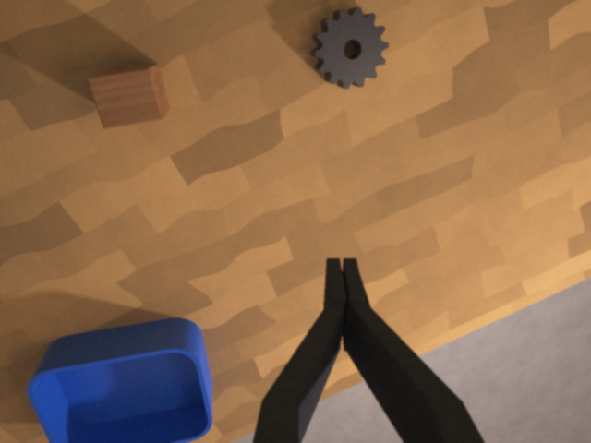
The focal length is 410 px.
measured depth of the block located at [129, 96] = 0.24 meters.
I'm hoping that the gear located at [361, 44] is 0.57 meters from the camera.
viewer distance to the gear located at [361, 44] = 0.28 meters.
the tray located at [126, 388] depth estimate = 0.37 meters.
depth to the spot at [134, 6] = 0.26 meters.
